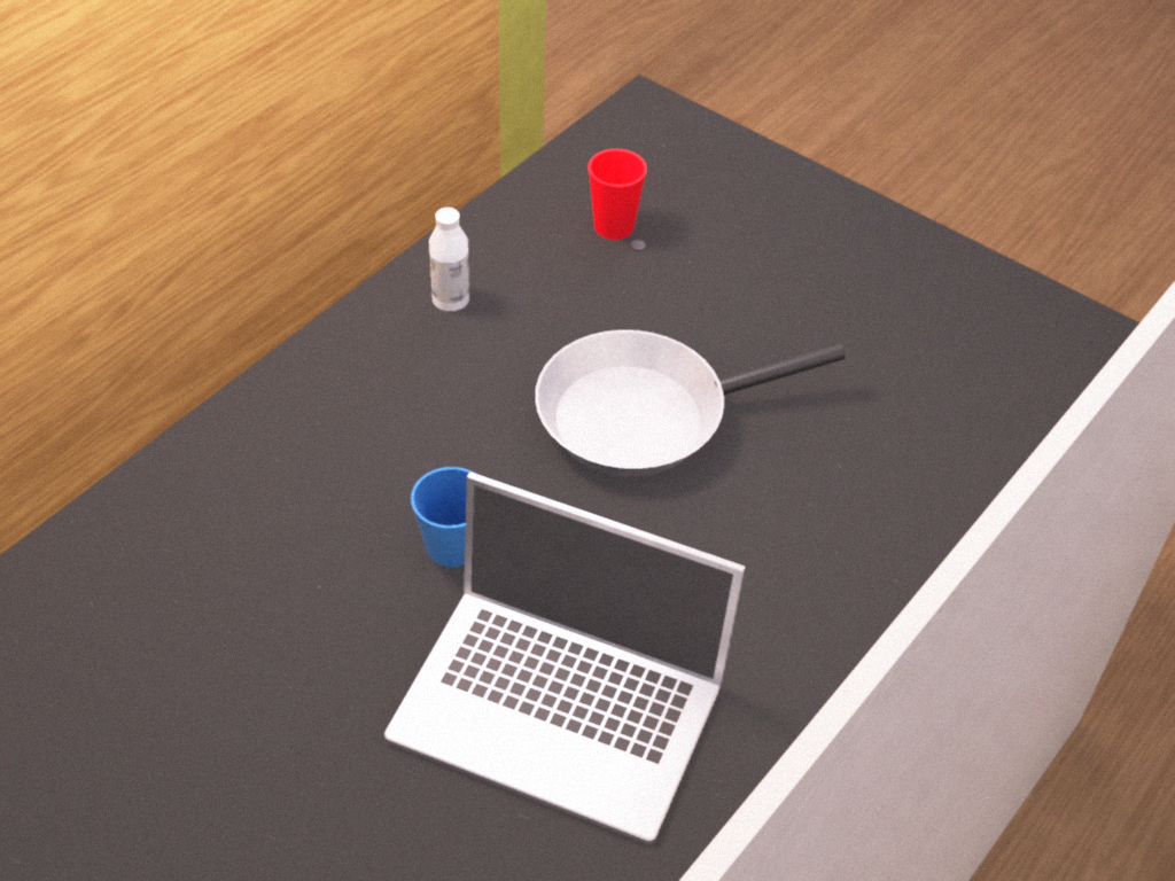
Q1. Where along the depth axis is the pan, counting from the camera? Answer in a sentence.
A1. It's 2.16 m away.

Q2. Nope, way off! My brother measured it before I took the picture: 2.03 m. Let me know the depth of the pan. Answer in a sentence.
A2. The depth is 2.03 m.

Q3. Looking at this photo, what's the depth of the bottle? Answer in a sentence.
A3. The depth is 2.06 m.

